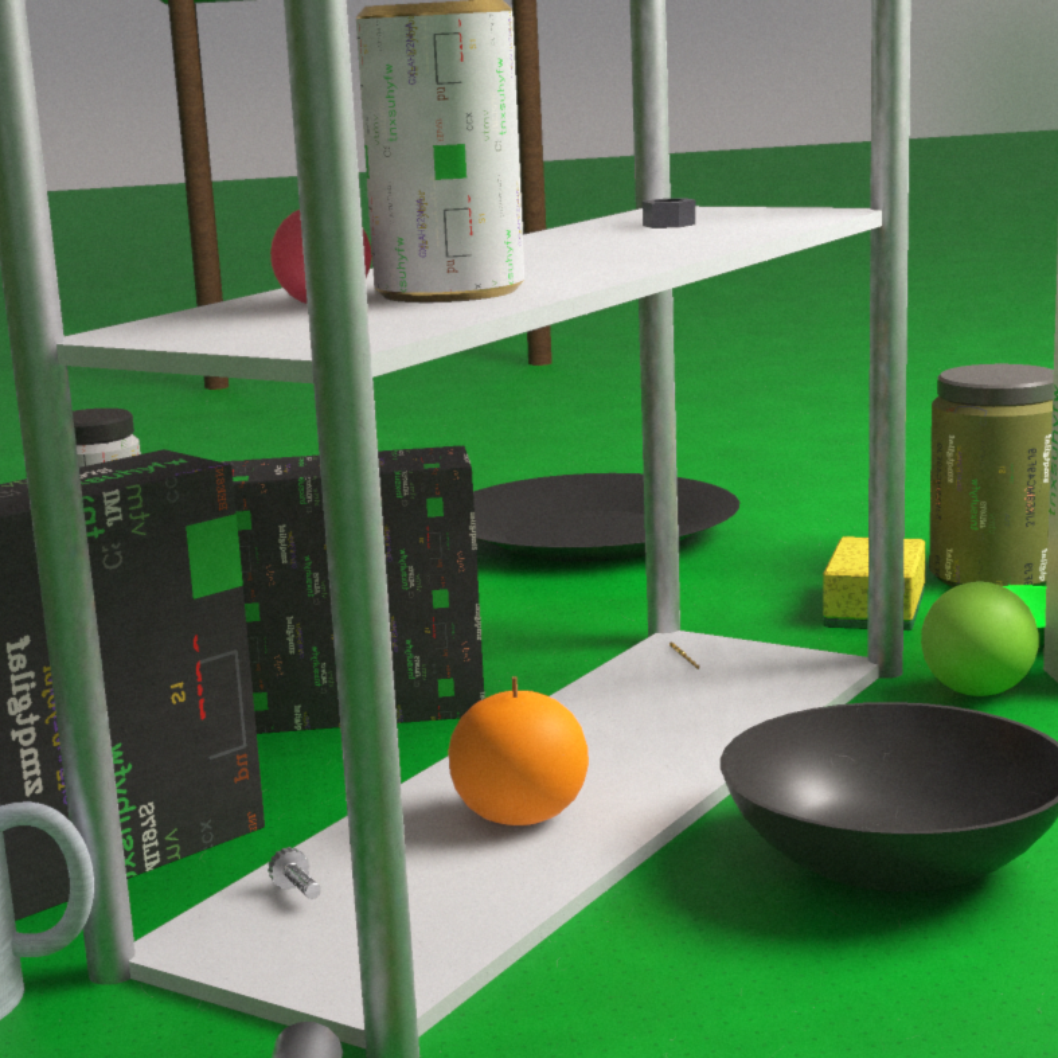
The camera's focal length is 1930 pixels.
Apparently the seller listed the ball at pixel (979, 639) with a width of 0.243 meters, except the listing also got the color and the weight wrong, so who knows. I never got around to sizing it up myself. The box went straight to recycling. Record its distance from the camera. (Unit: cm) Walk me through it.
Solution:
Physical size: about 6.5 cm
Edge pixels: (921, 639), (1038, 639)
Apparent size = 1038 - 921 = 117 px
Distance = focal length * physical size / apparent size = 1930 * 6.5 / 117 = 107.2 cm
